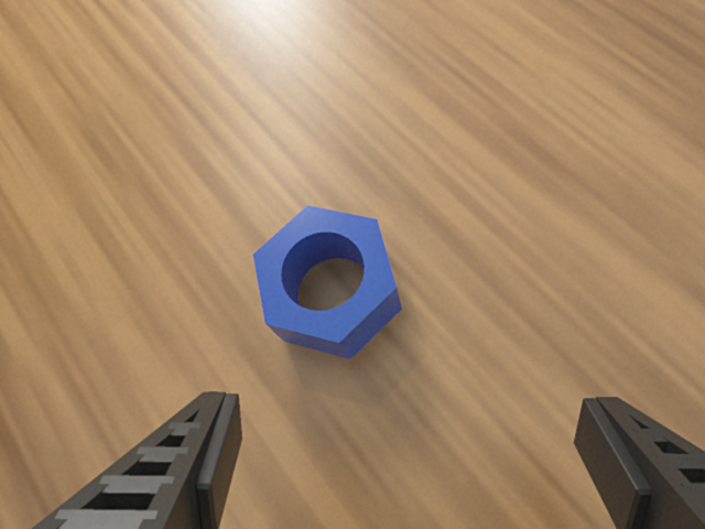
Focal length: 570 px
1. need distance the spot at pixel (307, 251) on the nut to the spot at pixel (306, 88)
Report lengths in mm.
61 mm
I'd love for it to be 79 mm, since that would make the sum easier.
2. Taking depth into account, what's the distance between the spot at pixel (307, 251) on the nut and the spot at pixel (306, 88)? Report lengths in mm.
61 mm
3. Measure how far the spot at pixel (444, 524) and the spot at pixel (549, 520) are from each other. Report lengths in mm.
23 mm
